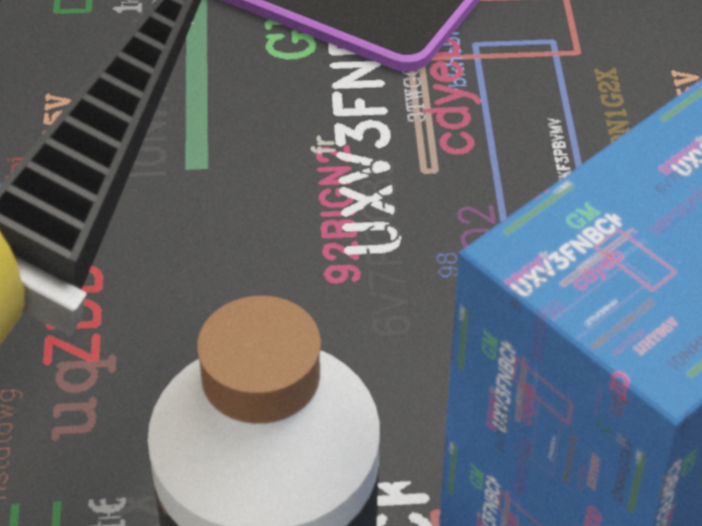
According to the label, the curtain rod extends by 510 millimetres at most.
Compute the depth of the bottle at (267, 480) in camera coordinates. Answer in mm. approximately 433 millimetres
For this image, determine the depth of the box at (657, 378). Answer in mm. approximately 361 millimetres
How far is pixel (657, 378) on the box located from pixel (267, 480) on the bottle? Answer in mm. approximately 115 millimetres
